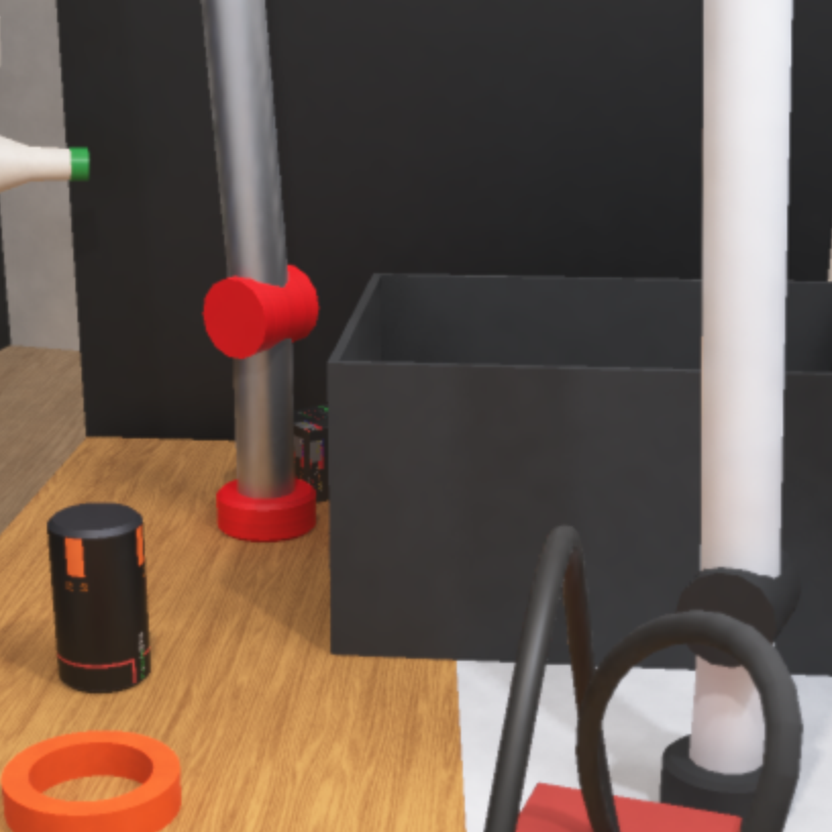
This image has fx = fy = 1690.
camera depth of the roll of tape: 982mm
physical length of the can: 132mm
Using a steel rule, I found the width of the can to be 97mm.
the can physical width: 97mm
